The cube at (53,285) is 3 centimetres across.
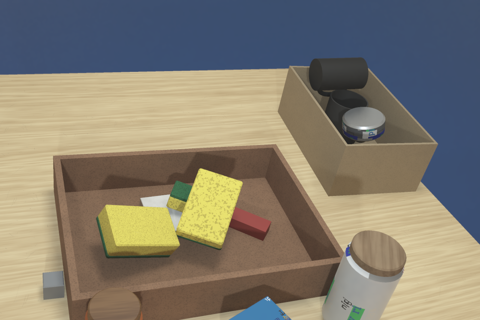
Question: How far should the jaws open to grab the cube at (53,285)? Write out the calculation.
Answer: Physical size ~ 3.0 cm (from the question)
There's nothing to calculate: the width is 3.0 cm.
